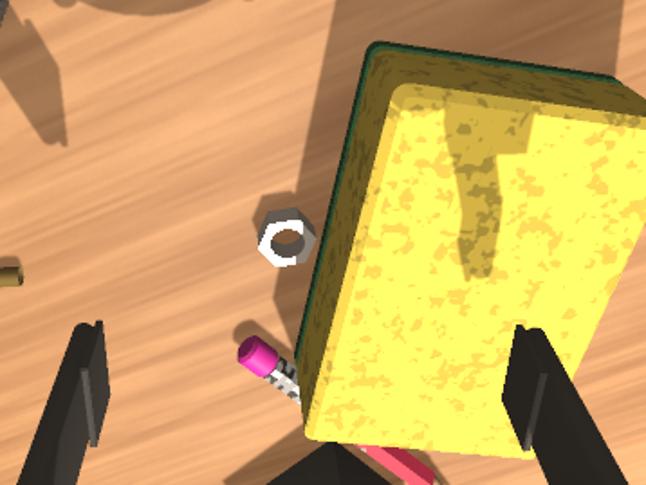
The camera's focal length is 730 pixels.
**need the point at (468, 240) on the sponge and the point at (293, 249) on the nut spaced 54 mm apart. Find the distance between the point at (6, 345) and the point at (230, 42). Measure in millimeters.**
106 mm.

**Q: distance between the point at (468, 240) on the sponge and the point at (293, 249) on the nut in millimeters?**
49 mm.

